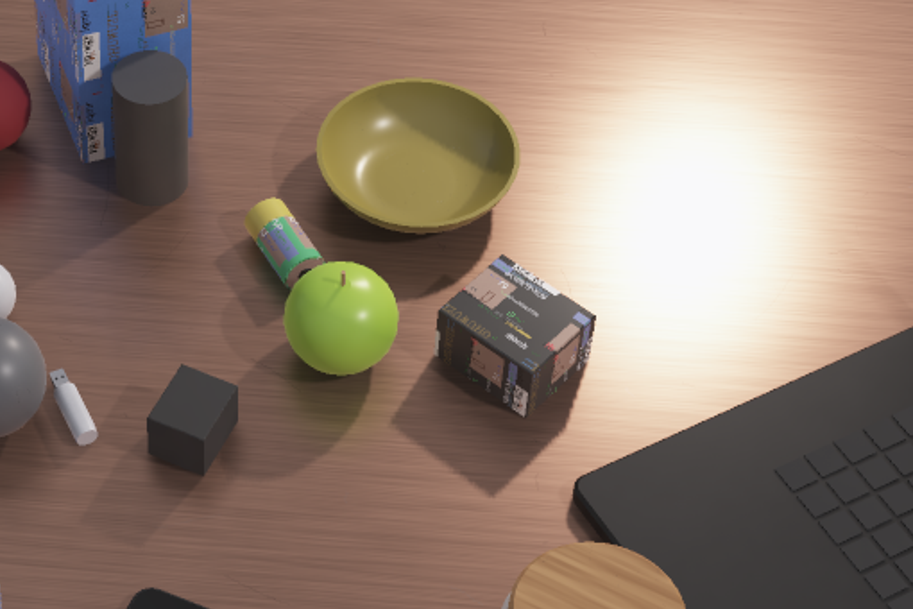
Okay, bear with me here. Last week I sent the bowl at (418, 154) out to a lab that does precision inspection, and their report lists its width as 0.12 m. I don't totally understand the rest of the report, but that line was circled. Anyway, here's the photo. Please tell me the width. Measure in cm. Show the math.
True size = 12.0 cm (as stated)
So the width is 12.0 cm.
